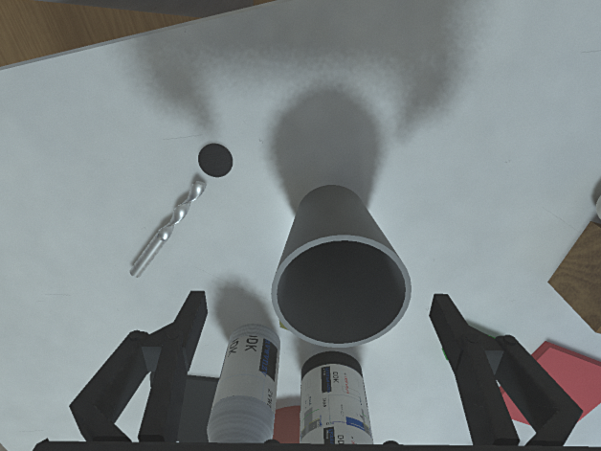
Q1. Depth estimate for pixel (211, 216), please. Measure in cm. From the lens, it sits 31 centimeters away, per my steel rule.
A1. 31 centimeters

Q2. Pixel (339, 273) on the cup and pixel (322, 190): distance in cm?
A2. about 6.4 centimeters

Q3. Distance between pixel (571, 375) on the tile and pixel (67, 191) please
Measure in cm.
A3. about 49.4 centimeters

